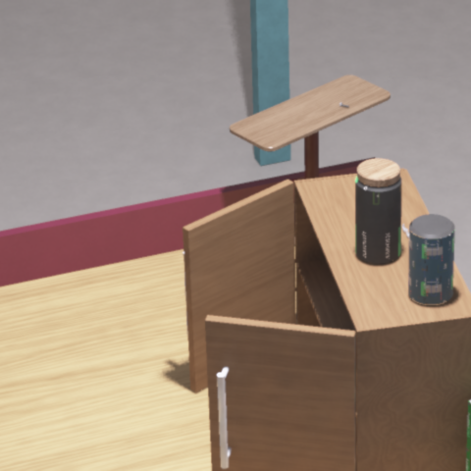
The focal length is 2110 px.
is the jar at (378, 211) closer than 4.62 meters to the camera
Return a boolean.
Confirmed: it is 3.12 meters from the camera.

true

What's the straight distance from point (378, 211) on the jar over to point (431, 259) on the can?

approx. 0.14 meters

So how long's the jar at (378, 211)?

approx. 0.16 meters

